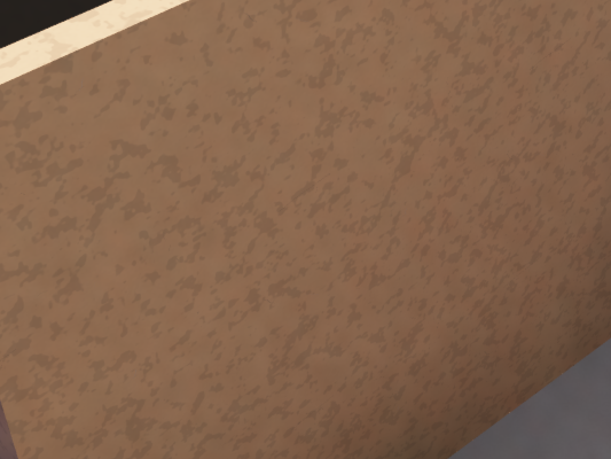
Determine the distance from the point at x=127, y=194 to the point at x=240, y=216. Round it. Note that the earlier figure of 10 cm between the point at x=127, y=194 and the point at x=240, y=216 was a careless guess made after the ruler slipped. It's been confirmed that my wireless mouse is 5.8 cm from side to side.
3 cm
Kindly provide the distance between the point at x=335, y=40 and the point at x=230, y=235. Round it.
4 cm
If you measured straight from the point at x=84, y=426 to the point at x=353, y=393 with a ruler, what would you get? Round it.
7 cm
